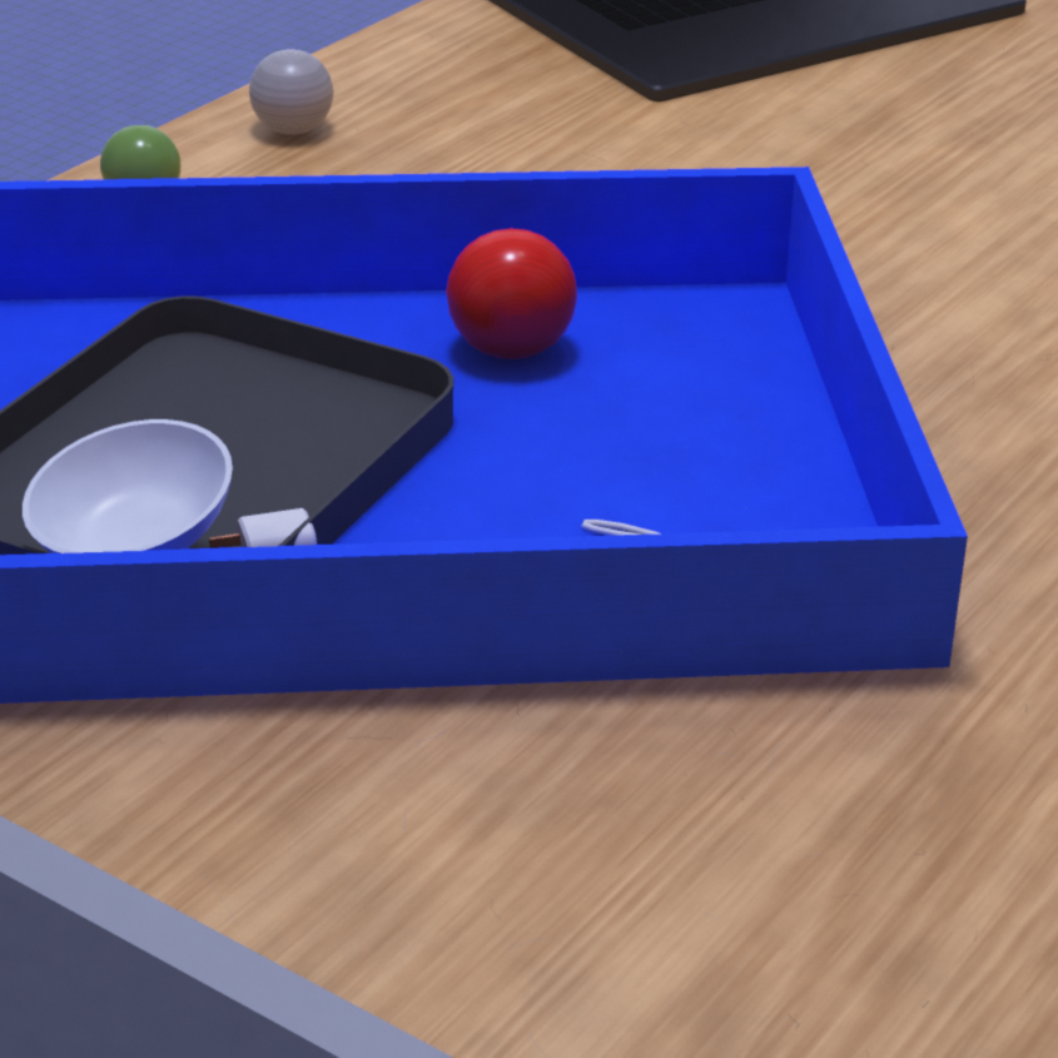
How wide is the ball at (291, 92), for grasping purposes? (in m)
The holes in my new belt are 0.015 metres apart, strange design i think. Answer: 0.05 metres.
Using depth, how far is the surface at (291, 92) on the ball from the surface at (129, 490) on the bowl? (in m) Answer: 0.49 metres.
